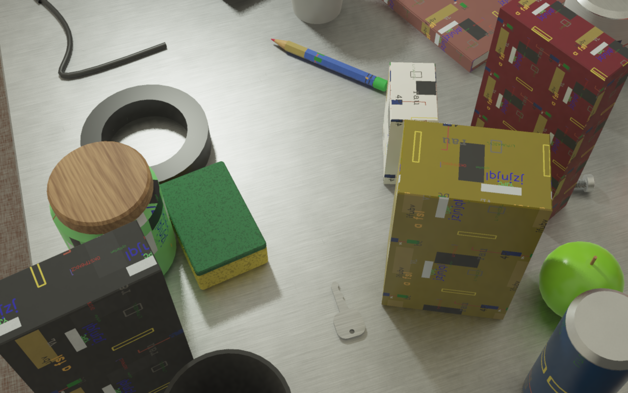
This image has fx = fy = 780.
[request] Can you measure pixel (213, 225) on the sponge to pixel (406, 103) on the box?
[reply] approx. 182 mm
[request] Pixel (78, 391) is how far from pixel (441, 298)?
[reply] approx. 271 mm
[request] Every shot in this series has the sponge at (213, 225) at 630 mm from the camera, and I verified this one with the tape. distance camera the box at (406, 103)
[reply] approx. 622 mm
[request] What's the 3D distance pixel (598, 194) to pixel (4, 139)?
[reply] approx. 1426 mm
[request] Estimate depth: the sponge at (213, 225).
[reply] 630 mm
